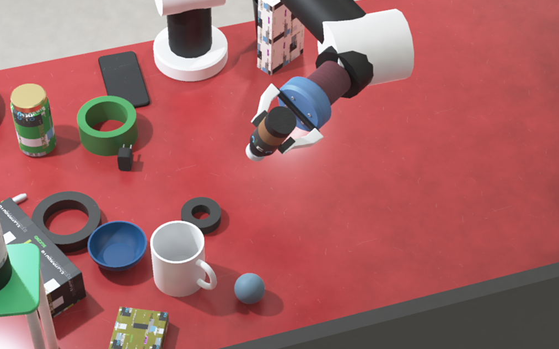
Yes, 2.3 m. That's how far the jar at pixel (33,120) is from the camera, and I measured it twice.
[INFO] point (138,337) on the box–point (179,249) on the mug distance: 0.23 m.
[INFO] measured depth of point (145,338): 2.05 m.
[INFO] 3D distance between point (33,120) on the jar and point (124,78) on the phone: 0.32 m.
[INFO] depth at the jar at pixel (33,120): 2.3 m.
